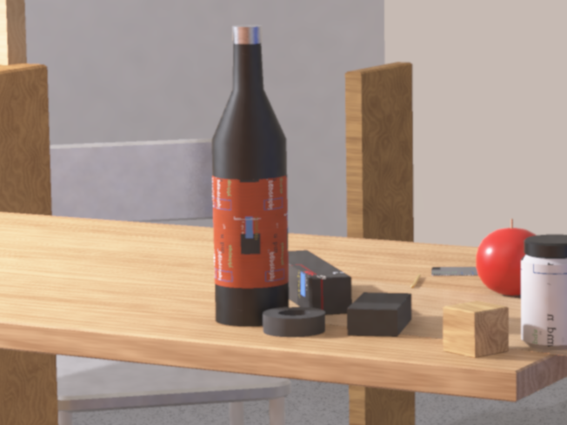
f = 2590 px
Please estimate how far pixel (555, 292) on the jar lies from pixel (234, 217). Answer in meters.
Roughly 0.35 meters.

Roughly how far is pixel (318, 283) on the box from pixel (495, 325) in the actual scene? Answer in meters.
Roughly 0.27 meters.

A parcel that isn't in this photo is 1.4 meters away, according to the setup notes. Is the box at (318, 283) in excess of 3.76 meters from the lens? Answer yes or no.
No.

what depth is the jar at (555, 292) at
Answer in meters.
Roughly 2.46 meters.

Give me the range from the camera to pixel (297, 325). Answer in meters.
Roughly 2.55 meters.

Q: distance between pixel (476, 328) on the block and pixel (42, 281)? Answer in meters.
Roughly 0.64 meters.

